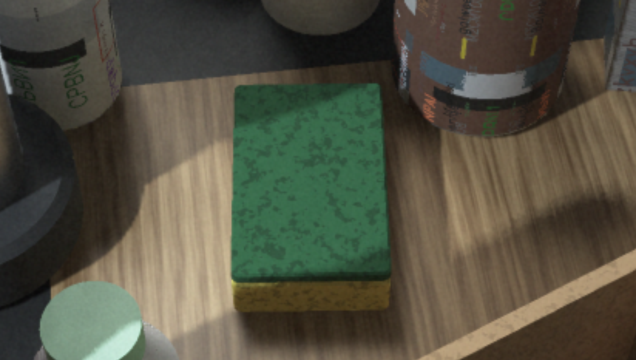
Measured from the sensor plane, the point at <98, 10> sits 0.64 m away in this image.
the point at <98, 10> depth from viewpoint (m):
0.64
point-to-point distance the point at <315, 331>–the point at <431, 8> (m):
0.143
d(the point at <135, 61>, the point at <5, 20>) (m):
0.099
